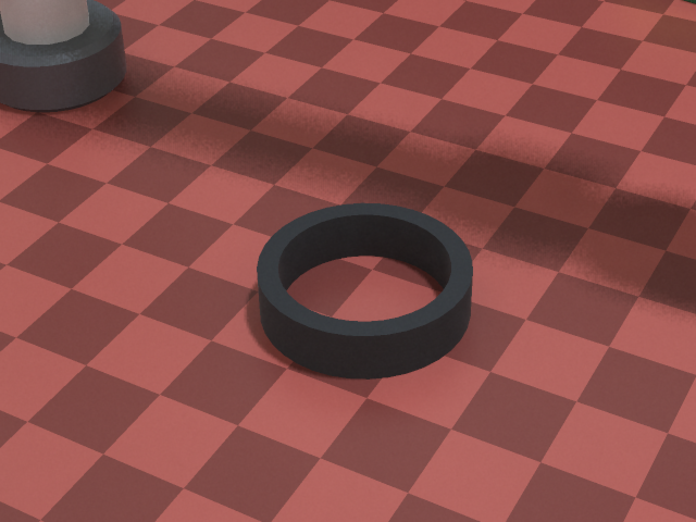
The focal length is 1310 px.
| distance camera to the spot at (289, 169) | 26.7 inches. |
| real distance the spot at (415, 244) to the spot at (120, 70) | 9.2 inches. |
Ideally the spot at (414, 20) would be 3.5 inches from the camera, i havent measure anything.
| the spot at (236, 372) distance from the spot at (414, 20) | 13 inches. |
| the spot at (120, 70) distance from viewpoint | 29.2 inches. |
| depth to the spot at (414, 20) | 31.8 inches. |
